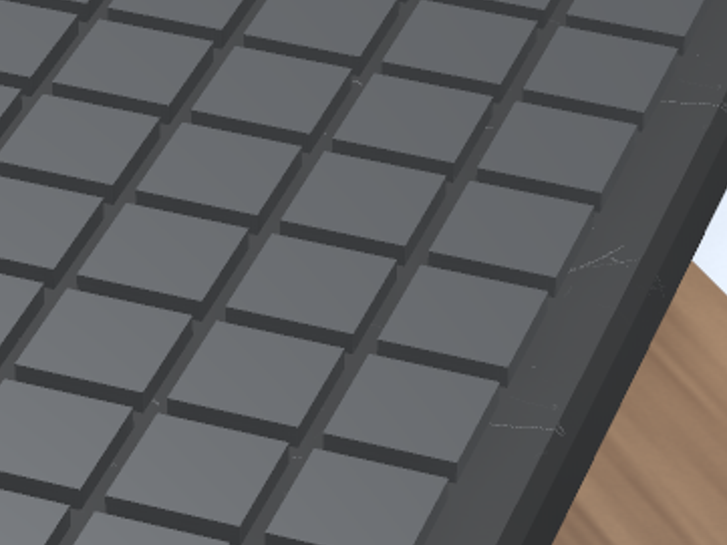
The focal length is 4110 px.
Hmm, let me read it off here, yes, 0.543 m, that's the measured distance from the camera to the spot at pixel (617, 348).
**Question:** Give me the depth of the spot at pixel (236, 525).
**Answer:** 0.504 m

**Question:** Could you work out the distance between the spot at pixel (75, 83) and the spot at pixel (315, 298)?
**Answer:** 0.062 m

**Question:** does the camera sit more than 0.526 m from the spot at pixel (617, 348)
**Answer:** yes

